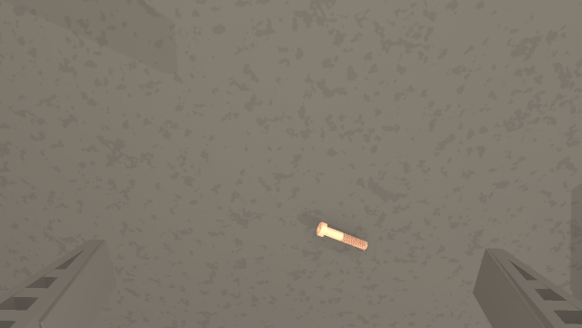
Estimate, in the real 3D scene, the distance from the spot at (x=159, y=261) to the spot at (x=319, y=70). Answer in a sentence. From the spot at (x=159, y=261) to the spot at (x=319, y=70) it is 12 centimeters.
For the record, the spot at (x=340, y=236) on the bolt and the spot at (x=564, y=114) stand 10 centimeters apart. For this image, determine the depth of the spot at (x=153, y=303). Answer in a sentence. The camera is separated from the spot at (x=153, y=303) by 19.3 centimeters.
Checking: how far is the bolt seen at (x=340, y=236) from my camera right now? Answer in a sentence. The distance from the camera to the bolt seen at (x=340, y=236) is 16.4 centimeters.
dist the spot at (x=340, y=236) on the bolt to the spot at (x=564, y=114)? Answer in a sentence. From the spot at (x=340, y=236) on the bolt to the spot at (x=564, y=114) it is 10 centimeters.
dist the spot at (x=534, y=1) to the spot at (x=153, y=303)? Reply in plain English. Straight-line distance, the spot at (x=534, y=1) to the spot at (x=153, y=303): 21.2 centimeters.
